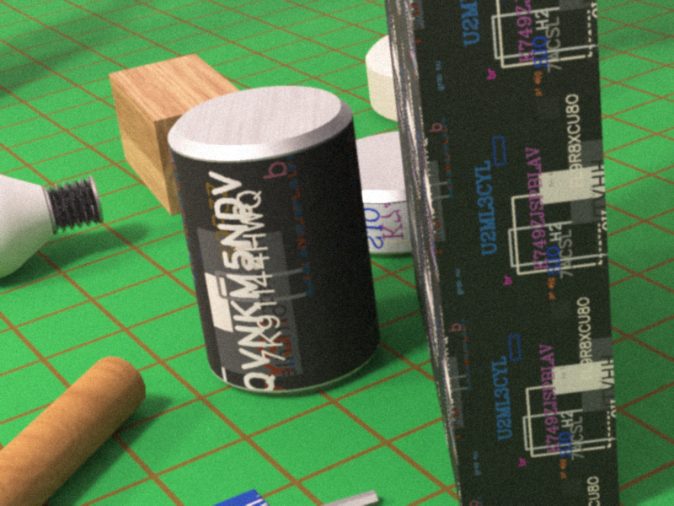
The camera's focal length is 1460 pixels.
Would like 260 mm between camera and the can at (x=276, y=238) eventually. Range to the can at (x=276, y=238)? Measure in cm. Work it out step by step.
Actual size ≈ 7.3 cm
Endpoints: (189, 257), (366, 225)
Apparent size = √((366 − 189)² + (257 − 225)²) = 180 px
Distance from the camera = focal length × actual size ÷ apparent size = 1460 × 7.3 ÷ 180 = 59.2 cm
